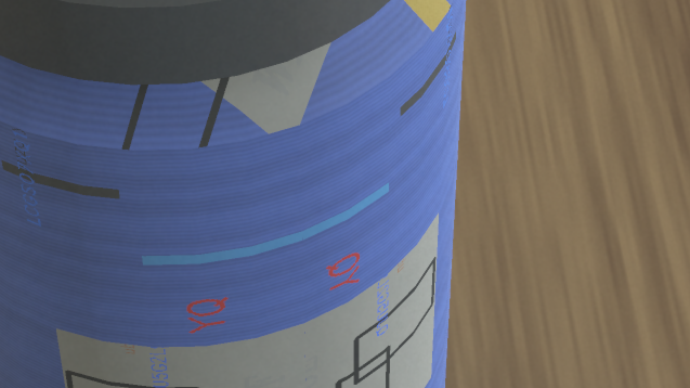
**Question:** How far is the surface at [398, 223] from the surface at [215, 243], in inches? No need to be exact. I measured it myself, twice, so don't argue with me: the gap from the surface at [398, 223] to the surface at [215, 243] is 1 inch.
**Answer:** 1 inch.

